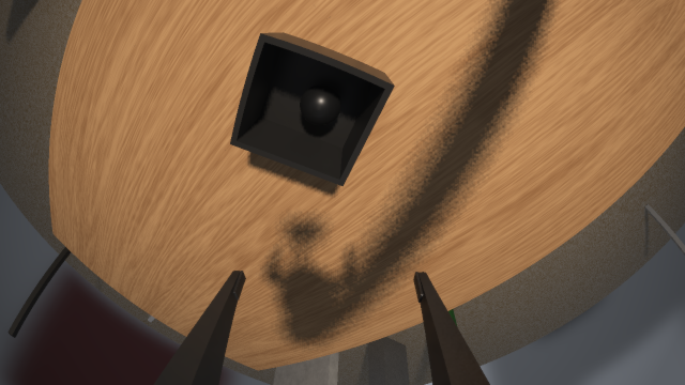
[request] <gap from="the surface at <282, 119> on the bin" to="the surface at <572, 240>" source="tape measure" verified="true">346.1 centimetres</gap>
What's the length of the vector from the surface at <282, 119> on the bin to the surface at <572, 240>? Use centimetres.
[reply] 346.1
